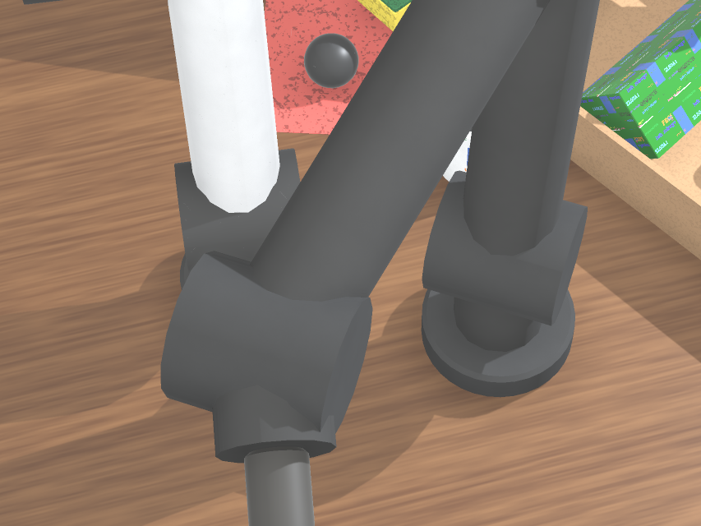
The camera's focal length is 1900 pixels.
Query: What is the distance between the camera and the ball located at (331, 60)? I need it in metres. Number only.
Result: 1.8
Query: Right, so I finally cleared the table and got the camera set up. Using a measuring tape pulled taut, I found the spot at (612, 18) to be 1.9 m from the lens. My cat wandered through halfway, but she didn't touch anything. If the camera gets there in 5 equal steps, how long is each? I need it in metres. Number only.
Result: 0.38
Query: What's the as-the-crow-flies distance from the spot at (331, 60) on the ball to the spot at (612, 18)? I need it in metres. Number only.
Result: 0.3
